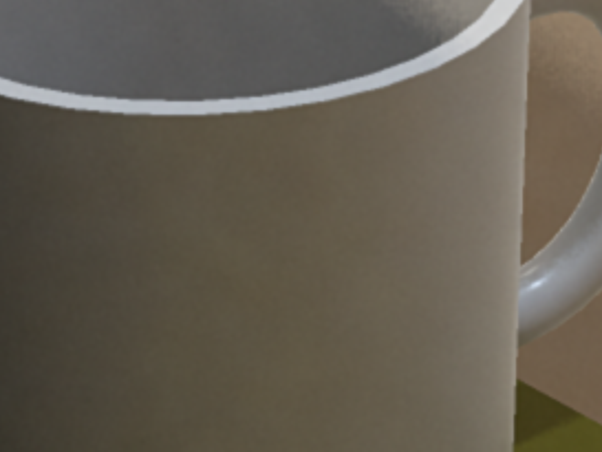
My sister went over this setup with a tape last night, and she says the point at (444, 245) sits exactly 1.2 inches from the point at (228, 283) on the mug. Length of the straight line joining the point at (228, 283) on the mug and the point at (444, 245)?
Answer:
1.2 inches
